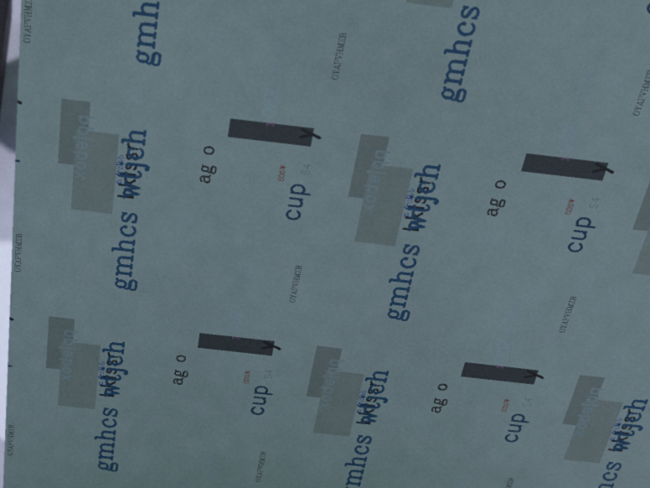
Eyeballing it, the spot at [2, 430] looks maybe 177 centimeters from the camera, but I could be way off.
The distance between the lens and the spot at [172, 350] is 37 centimeters.
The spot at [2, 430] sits 50 centimeters from the camera.
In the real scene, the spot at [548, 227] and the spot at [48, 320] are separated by 11 centimeters, point to point.
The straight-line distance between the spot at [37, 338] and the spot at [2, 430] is 14 centimeters.
